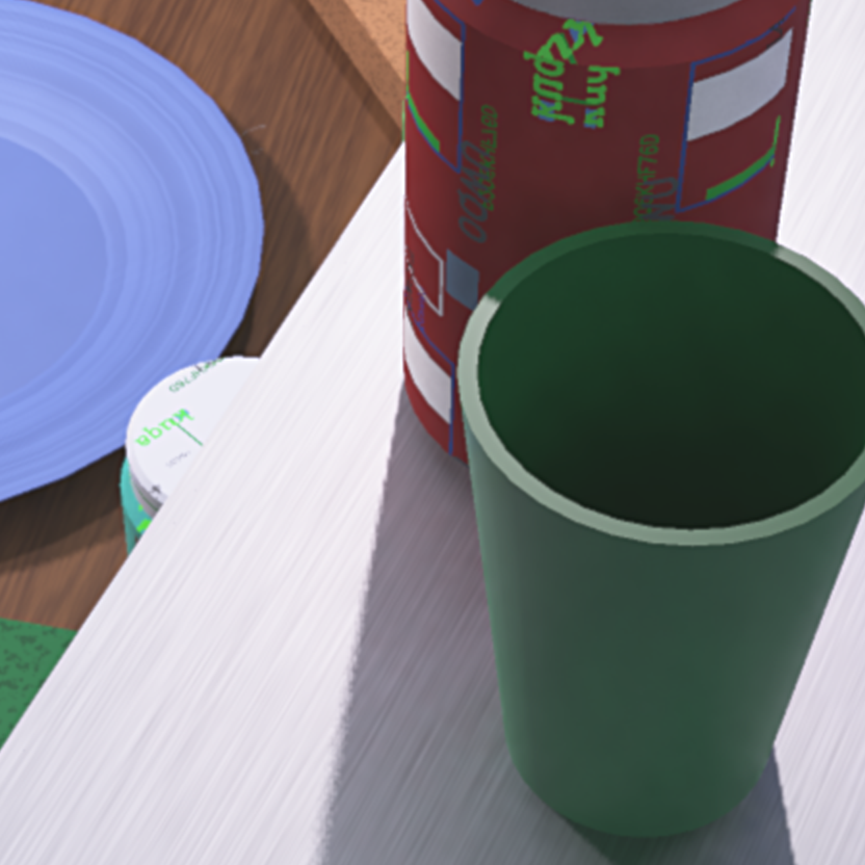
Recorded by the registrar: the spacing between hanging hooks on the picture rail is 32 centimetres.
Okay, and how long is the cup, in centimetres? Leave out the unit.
10.7
